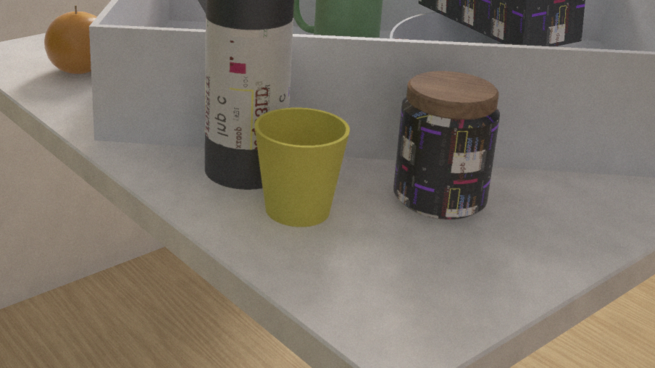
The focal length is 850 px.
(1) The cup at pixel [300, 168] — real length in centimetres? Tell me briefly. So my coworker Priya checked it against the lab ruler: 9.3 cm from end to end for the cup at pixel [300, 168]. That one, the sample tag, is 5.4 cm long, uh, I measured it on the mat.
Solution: The true length of the cup at pixel [300, 168], not its pixel size, is 9.3 cm.
